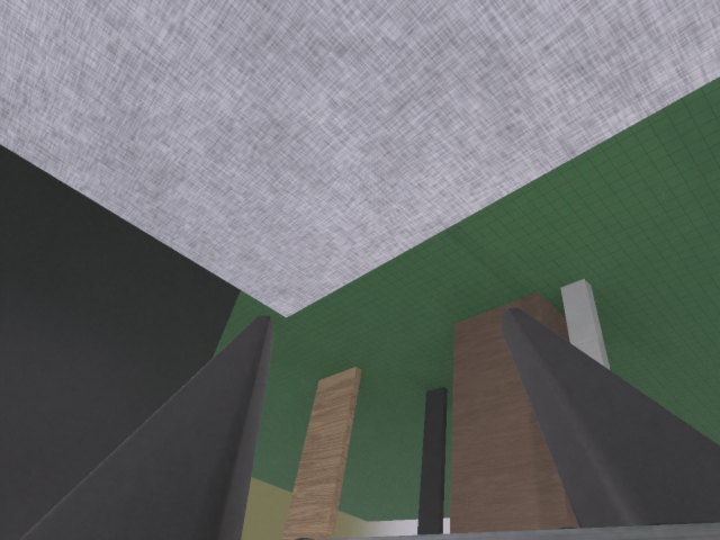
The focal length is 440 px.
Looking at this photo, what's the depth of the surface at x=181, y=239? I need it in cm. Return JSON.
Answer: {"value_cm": 53.1}
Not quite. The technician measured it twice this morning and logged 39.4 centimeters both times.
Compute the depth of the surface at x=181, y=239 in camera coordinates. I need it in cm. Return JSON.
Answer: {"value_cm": 39.4}
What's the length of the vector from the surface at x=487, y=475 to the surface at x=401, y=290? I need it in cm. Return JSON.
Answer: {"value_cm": 58.6}
